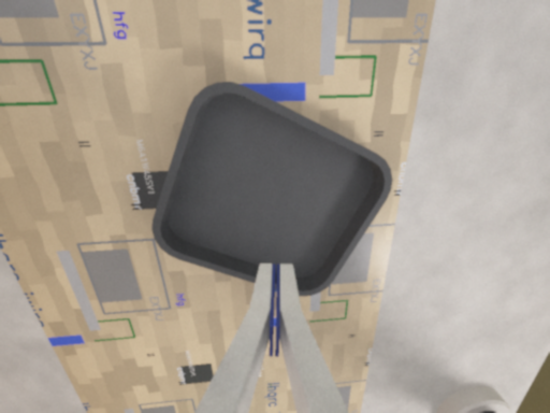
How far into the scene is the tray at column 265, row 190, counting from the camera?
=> 195 millimeters
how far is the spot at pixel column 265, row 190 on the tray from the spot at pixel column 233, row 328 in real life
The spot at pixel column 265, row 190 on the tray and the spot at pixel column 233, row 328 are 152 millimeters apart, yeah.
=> 152 millimeters
